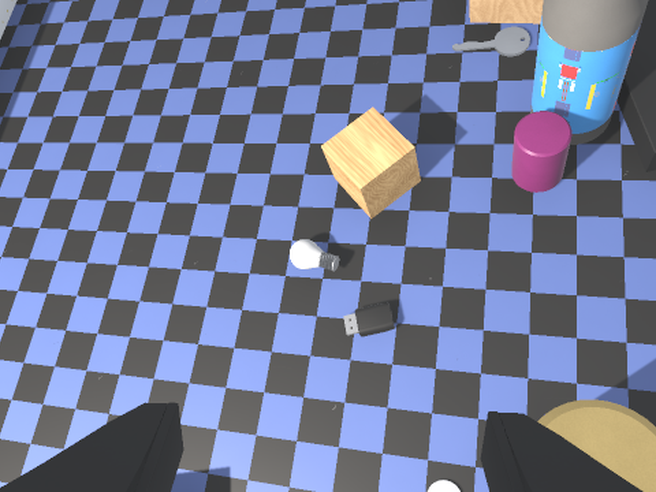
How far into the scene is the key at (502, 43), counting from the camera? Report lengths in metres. 0.511 m
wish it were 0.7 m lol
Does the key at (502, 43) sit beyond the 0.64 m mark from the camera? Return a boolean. false
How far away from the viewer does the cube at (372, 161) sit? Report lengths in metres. 0.44 m
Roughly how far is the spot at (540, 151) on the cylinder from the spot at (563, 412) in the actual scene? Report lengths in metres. 0.192 m
